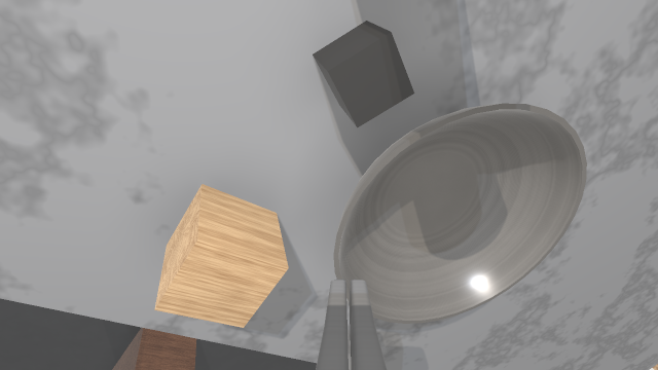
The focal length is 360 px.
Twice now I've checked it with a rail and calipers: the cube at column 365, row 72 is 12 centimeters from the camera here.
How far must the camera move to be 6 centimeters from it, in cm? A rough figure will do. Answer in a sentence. Going by the figure you gave, it's 6 centimeters.
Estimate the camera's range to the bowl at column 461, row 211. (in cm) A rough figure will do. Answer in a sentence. The camera is 20 centimeters from the bowl at column 461, row 211.
